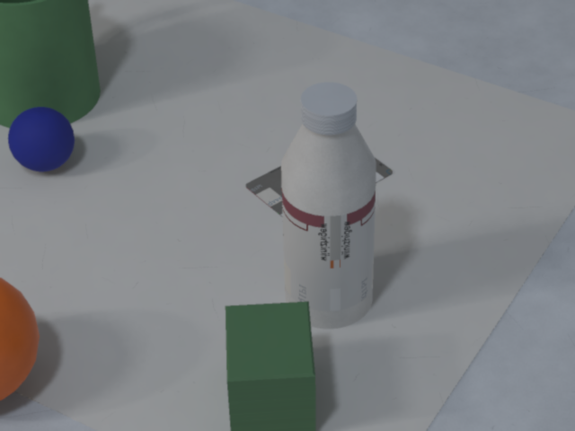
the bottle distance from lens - 74.1 cm
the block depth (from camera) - 71.3 cm
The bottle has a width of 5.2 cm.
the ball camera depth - 88.4 cm
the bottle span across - 5.2 cm
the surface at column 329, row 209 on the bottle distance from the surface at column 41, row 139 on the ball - 24 cm
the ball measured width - 4.2 cm
